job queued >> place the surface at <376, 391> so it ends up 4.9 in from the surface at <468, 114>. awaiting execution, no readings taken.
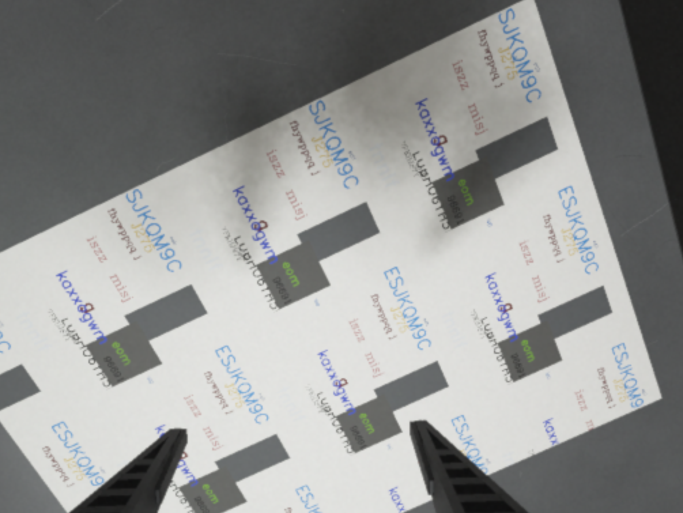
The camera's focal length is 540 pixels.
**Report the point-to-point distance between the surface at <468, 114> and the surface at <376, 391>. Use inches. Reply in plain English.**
About 5.4 in.

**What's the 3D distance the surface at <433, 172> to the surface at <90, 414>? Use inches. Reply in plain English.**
Around 7.7 in, point to point.

